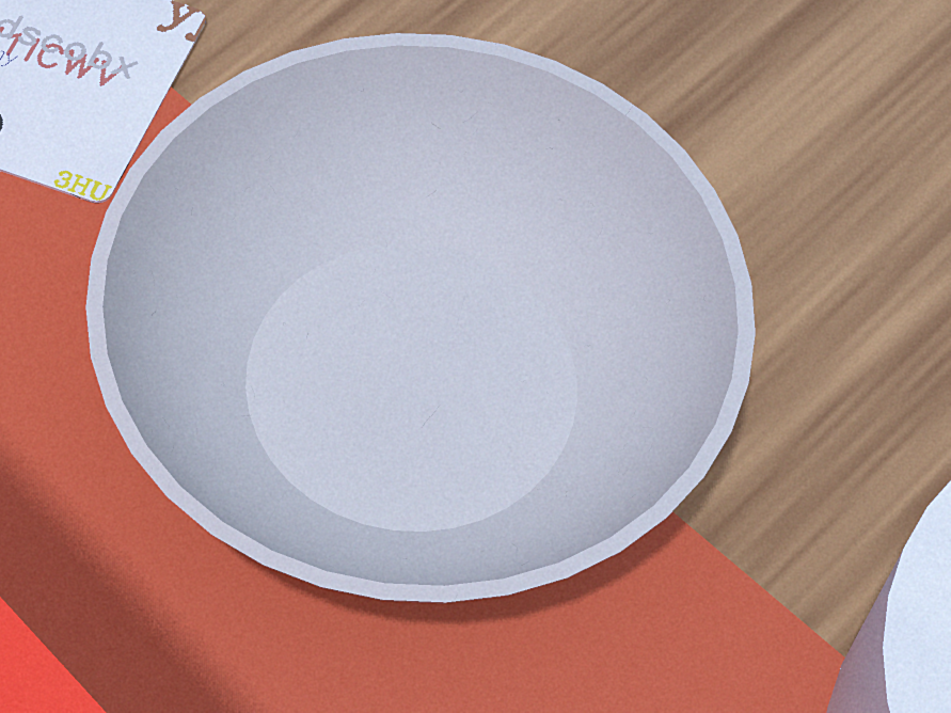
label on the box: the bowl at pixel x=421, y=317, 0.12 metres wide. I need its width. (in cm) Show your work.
Physical size: about 12.0 cm (as stated)
Answer: 12.0 cm
